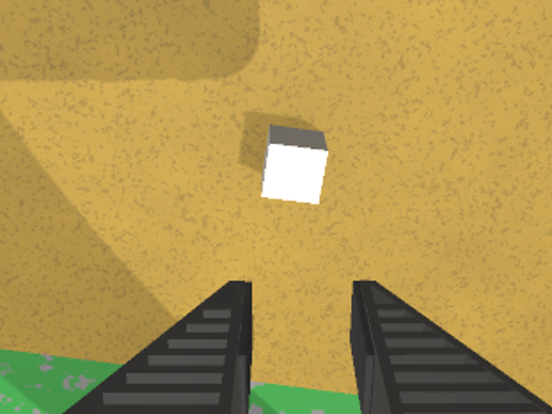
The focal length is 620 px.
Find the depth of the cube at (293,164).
24.2 centimetres
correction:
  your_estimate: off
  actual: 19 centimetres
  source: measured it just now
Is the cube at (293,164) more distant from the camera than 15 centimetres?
Yes
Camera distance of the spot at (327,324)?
23.8 centimetres
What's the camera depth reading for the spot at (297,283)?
23 centimetres
